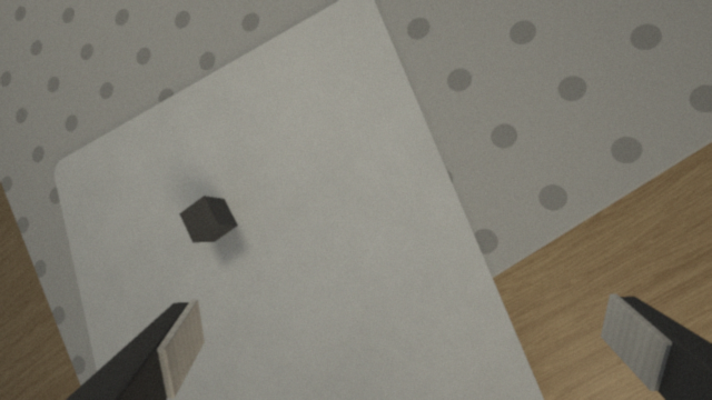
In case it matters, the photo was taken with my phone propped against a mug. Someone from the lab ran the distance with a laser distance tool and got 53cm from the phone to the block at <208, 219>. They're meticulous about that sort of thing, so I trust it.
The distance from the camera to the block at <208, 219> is 53cm.
